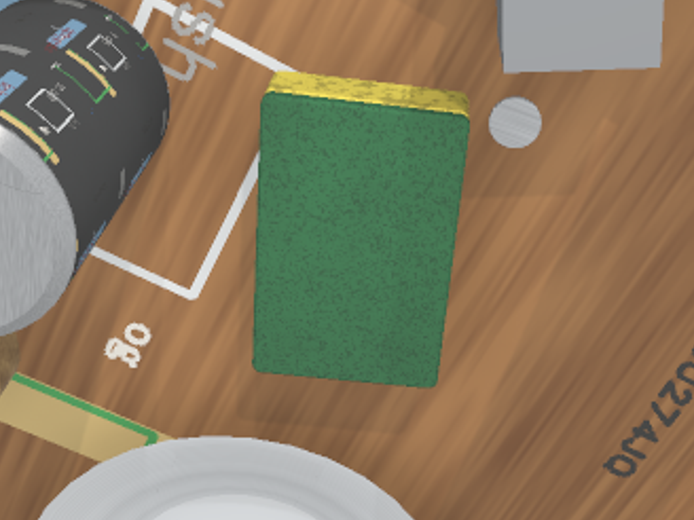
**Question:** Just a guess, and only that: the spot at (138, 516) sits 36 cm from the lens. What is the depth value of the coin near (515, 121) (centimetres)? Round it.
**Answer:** 40 cm

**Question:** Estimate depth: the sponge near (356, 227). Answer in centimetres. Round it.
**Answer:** 39 cm

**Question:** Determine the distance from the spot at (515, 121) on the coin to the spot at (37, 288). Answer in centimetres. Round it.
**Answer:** 18 cm

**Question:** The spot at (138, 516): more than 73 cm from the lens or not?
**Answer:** no

